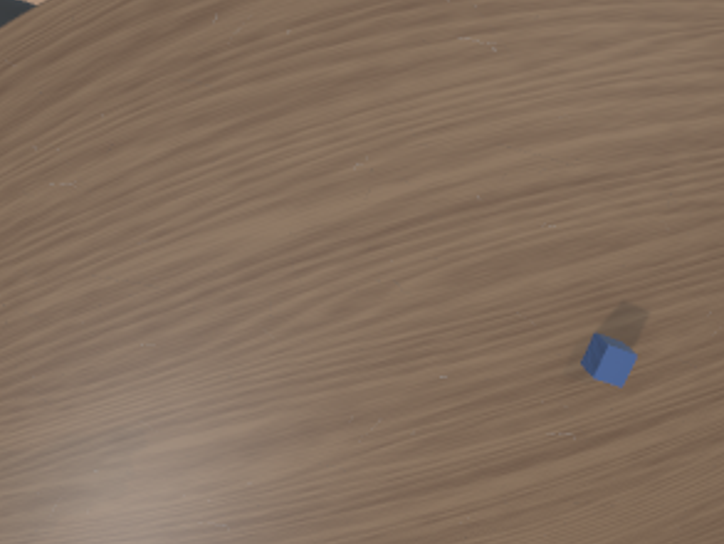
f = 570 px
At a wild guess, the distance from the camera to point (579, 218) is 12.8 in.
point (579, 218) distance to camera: 13.3 in
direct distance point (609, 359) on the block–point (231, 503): 11.1 in
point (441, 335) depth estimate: 14 in
